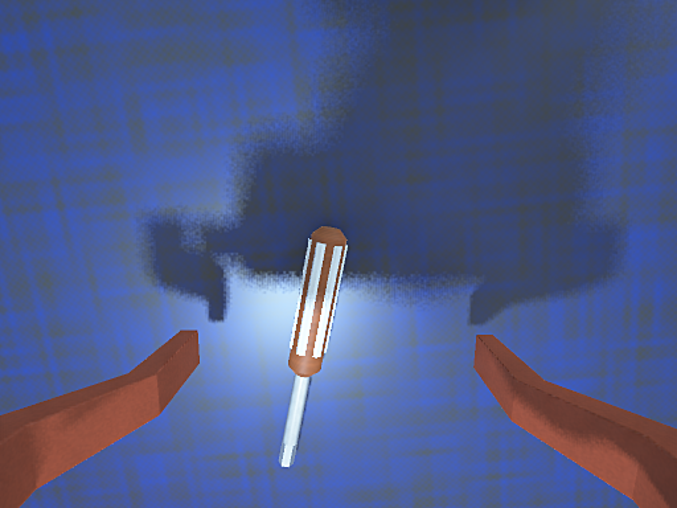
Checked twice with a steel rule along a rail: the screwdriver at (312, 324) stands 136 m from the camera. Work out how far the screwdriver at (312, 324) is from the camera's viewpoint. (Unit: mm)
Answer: That 136 m doesn't fit this picture. I'd estimate 136 millimeters.
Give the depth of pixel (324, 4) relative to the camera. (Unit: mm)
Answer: around 130 millimeters
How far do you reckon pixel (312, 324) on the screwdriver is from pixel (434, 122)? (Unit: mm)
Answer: around 84 millimeters
